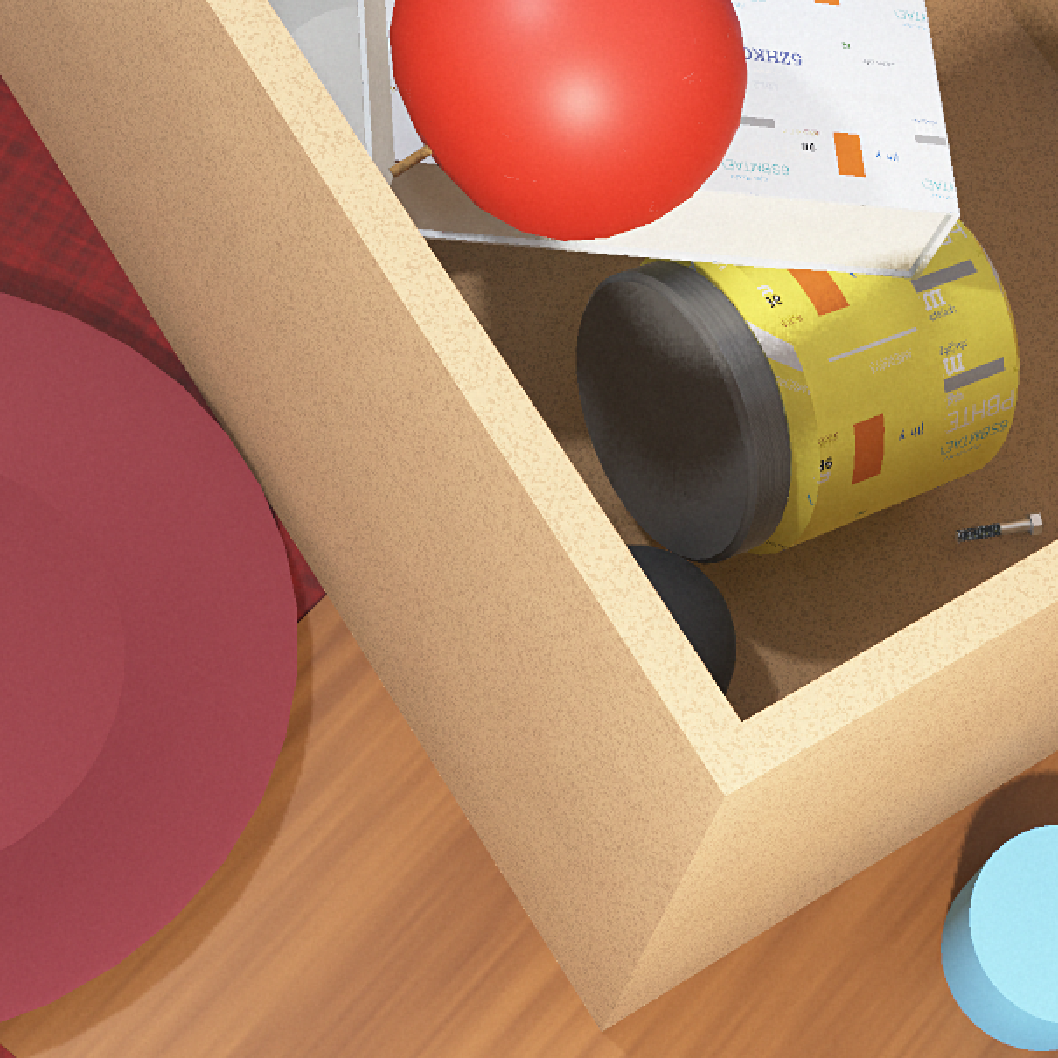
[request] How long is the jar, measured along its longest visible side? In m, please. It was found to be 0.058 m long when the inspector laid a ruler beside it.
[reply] 0.058
